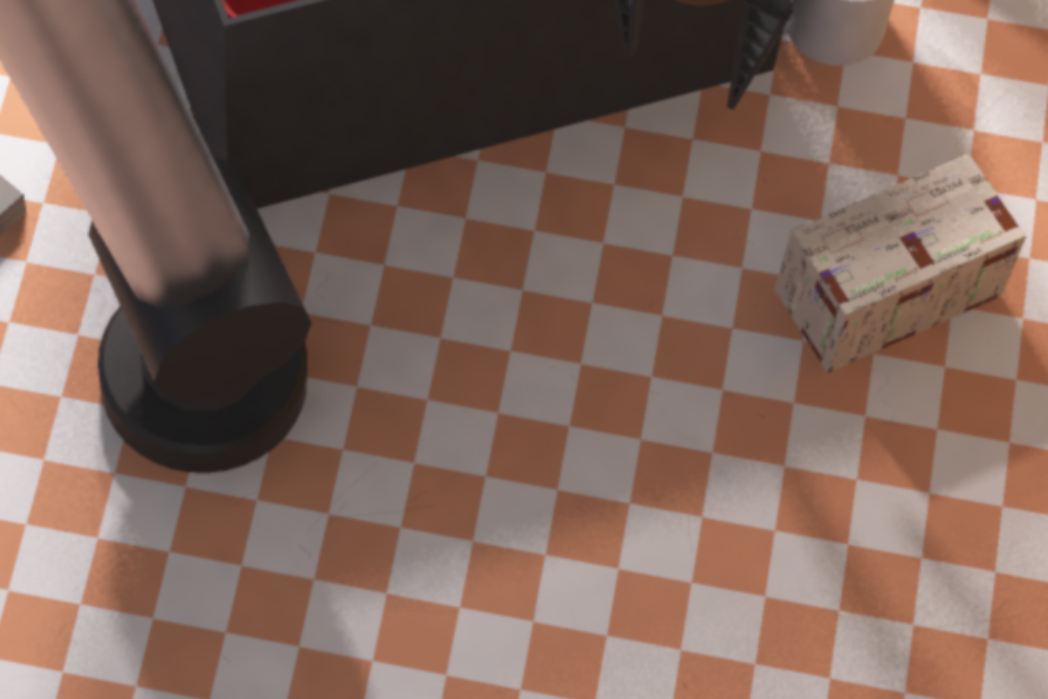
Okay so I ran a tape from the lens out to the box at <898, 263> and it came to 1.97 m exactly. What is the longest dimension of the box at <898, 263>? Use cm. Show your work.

Distance from the camera ≈ 197.0 cm, as given
Edge pixels: (789, 310), (1009, 213)
Size in the image = √((1009 - 789)² + (310 - 213)²) = 240 px
Focal length ≈ 3140 px
Physical size = distance from the camera × size in the image / focal length = 197.0 × 240 / 3140 = 15.1 cm
